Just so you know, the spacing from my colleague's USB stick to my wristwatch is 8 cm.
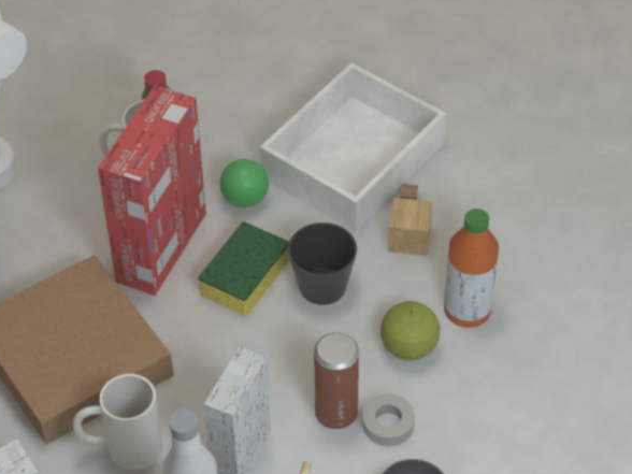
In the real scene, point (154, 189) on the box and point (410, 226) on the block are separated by 35 cm, point to point.
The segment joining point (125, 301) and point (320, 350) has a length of 30 cm.
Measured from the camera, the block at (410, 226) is 217 cm away.
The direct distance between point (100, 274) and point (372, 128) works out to 47 cm.
